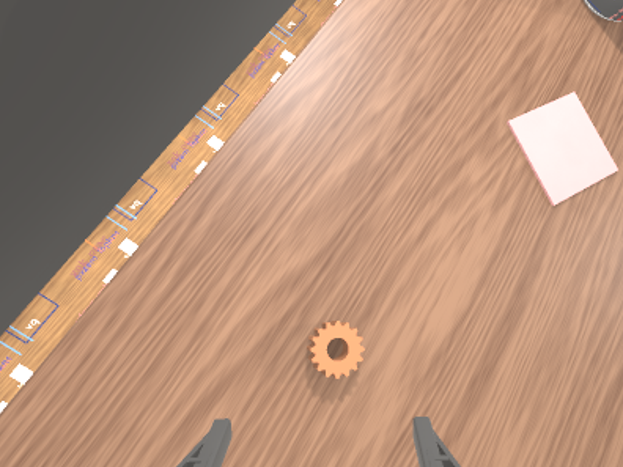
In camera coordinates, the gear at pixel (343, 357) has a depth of 10.4 inches.
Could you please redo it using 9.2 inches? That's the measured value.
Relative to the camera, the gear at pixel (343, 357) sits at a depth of 9.2 inches.
